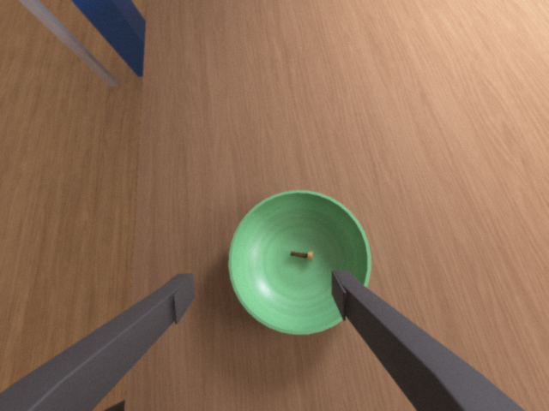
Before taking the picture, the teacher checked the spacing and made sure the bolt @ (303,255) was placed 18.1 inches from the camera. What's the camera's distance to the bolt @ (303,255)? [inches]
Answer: 18.1
